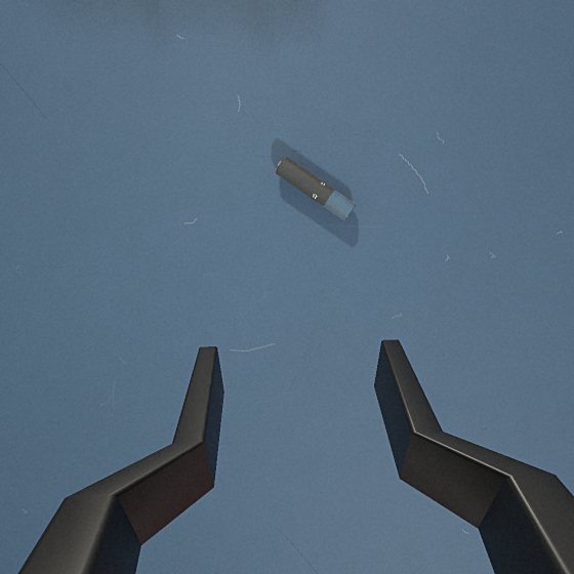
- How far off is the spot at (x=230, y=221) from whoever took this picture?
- ~22.4 cm
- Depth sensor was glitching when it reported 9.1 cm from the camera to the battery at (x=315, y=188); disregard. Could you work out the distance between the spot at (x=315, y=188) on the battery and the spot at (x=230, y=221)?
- ~5 cm
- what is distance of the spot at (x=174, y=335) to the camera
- ~23.3 cm
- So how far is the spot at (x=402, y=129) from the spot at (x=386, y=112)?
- ~1.2 cm
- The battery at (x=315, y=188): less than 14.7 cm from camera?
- no
